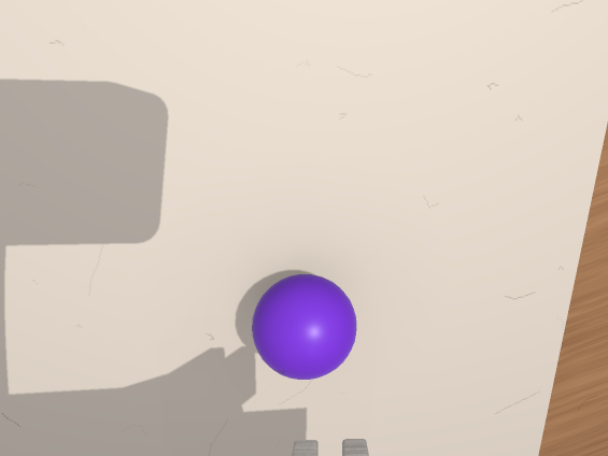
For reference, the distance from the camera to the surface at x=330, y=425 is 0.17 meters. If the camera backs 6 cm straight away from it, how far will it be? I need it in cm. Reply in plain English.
That would be 23 cm.
